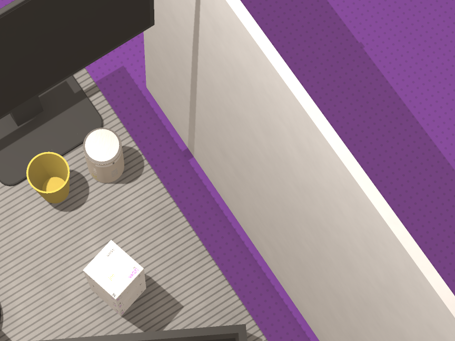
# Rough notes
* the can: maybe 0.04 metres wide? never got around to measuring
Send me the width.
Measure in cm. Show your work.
Depth ≈ 162.2 cm
Edges: (86, 159), (122, 150)
Apparent size = √((122 − 86)² + (159 − 150)²) = 37 px
Focal length ≈ 960 px
True size = depth × apparent size ÷ focal length = 162.2 × 37 ÷ 960 = 6.3 cm
